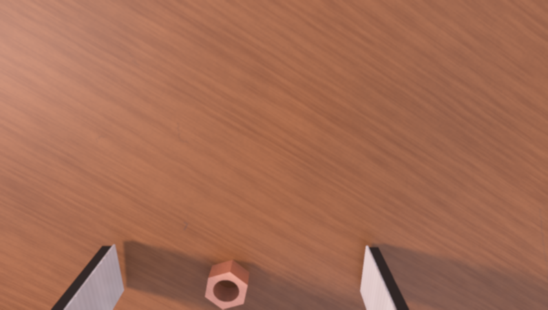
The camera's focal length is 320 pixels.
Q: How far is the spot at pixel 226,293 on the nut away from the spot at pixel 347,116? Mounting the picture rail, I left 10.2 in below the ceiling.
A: 2.8 in.
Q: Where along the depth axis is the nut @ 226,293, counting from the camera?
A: 4.3 in.
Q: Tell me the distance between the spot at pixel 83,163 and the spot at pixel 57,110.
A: 0.7 in.
